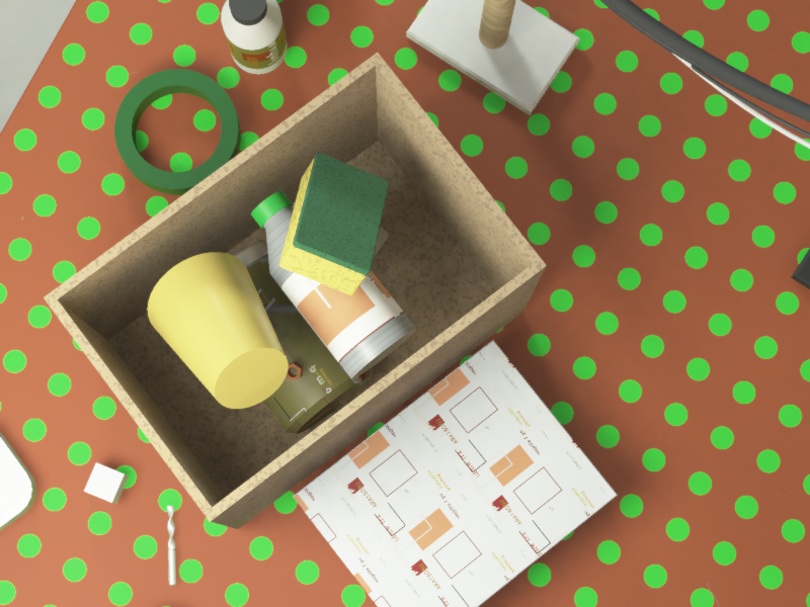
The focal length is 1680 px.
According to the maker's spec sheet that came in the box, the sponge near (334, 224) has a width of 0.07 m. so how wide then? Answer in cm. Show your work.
True size ≈ 7.0 cm (given)
Answer: 7.0 cm
